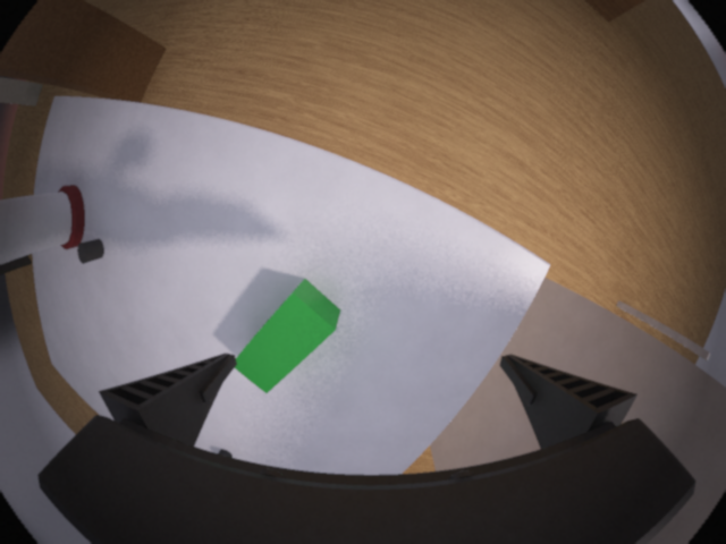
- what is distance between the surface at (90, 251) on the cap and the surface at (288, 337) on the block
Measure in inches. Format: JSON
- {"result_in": 10.8}
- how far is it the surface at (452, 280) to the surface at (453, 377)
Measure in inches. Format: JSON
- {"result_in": 4.1}
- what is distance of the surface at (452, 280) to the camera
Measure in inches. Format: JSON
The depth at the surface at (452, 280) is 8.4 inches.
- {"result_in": 8.4}
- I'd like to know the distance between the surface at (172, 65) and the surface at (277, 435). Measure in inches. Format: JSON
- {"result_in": 58.9}
